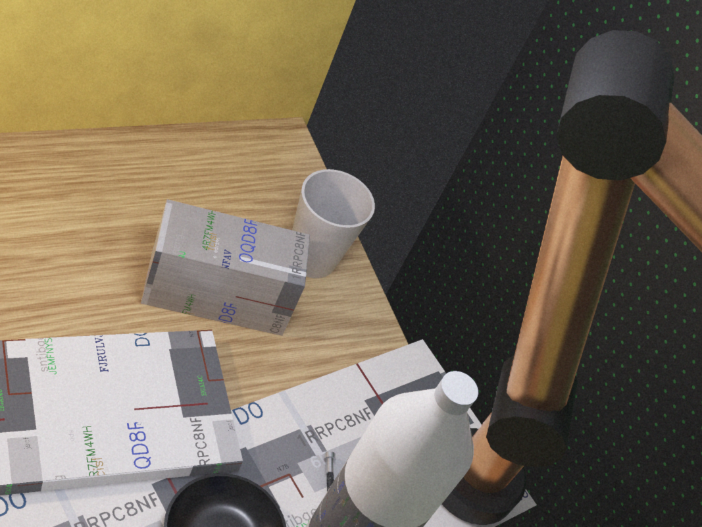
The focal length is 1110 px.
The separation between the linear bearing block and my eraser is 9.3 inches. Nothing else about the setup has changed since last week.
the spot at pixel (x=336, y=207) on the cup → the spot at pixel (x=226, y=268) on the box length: 7.7 inches
